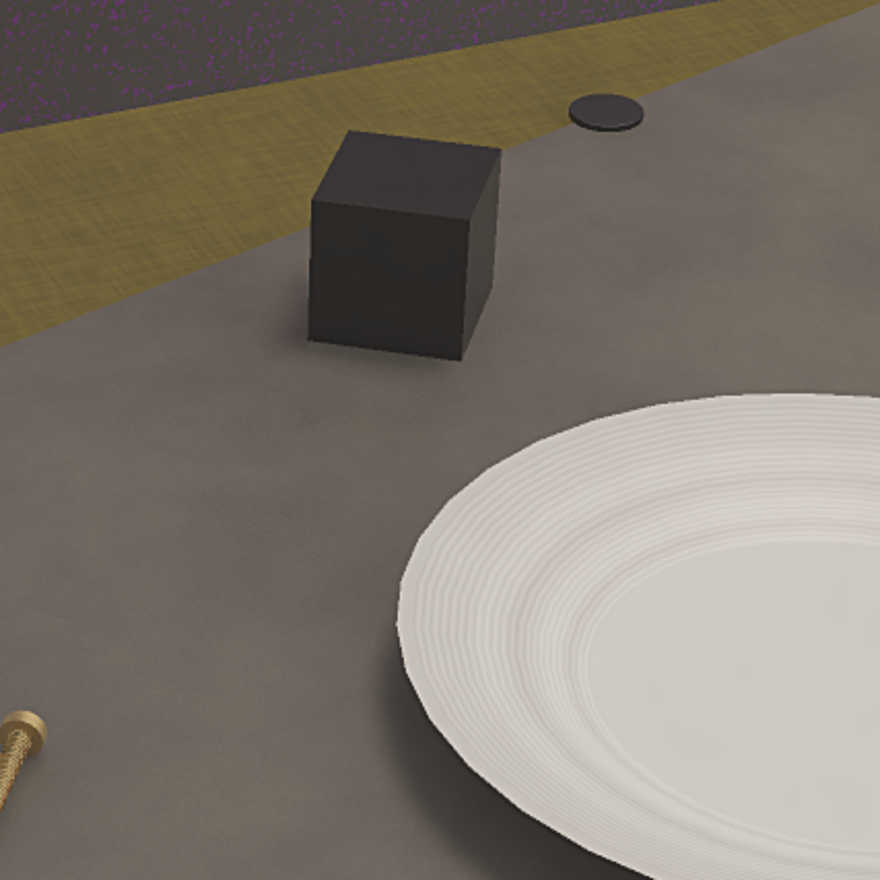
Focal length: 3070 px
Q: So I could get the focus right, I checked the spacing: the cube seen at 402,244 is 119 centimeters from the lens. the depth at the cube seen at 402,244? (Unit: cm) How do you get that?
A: Depth = 119.0 cm (given)
So the depth is 119.0 cm.
